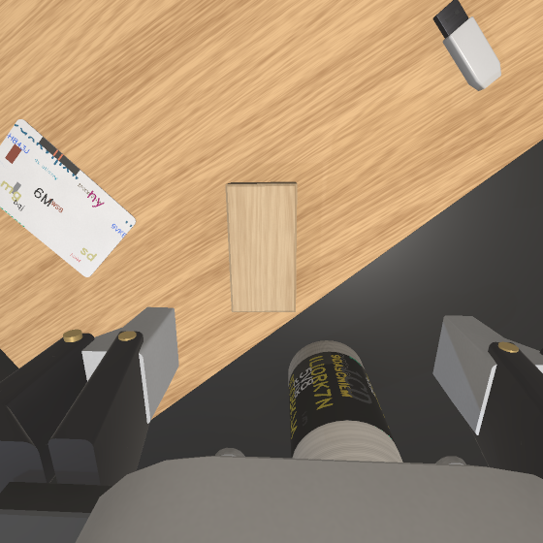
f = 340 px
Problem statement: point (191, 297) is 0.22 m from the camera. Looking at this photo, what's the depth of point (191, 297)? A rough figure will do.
0.22 m.
